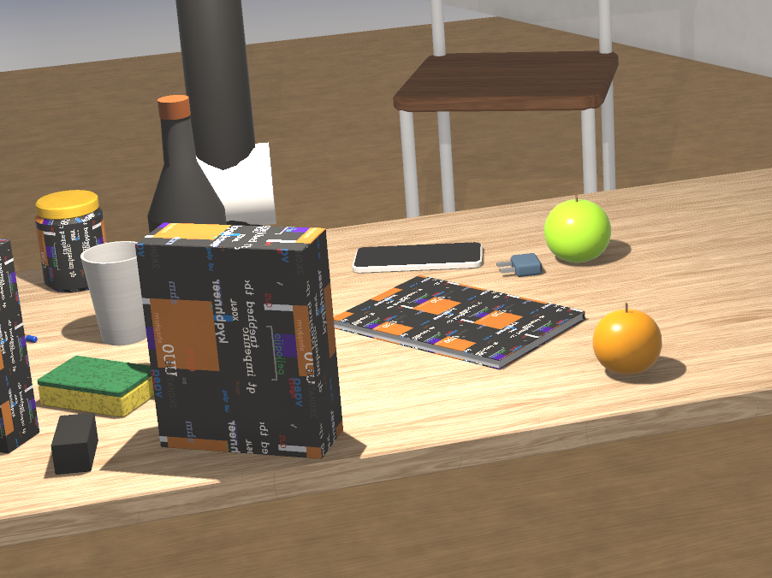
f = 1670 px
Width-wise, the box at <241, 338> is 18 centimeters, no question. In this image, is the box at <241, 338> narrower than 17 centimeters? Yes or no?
no
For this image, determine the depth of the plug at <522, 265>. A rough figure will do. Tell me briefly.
The depth is 203 centimeters.
